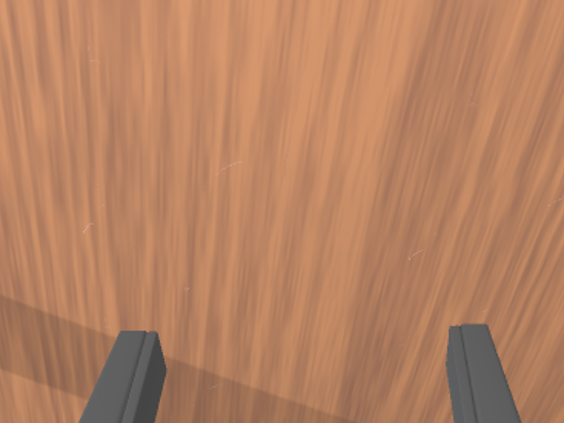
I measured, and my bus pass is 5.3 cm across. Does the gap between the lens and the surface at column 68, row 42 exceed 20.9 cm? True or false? True.
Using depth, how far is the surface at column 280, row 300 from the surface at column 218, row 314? Around 3.8 cm.
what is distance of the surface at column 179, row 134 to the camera Around 36.3 cm.
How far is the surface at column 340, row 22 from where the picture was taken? Around 32.2 cm.
